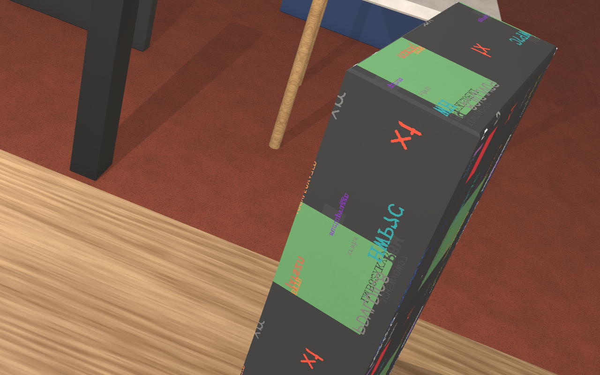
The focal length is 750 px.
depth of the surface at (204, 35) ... 229.5 cm.
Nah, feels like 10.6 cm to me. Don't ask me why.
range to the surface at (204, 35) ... 229.5 cm.
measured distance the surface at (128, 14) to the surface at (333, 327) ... 126.2 cm.
